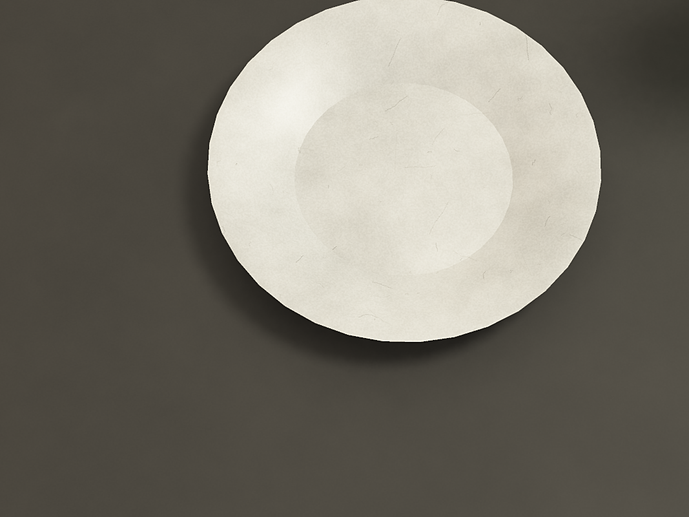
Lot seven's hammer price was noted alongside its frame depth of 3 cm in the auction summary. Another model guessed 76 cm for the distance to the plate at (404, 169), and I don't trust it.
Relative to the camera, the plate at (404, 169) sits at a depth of 90 cm.
